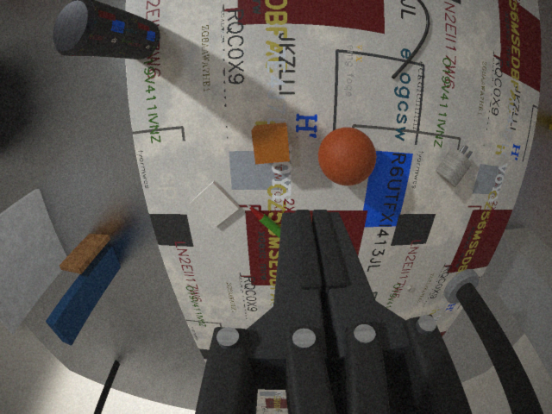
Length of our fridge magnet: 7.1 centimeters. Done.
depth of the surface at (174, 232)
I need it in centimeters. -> 35.7 centimeters
